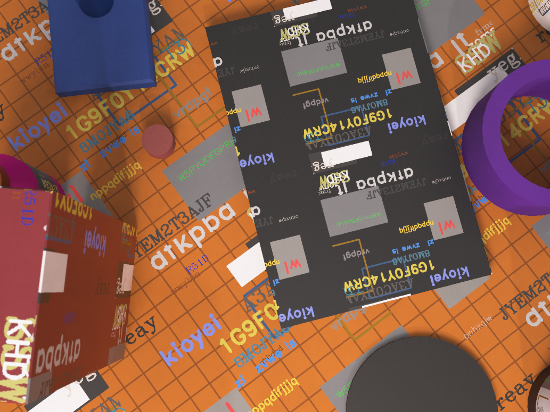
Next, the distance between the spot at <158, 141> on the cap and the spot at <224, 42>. About 0.086 m.
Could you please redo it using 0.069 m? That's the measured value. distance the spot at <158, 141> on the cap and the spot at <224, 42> Straight line: 0.069 m.
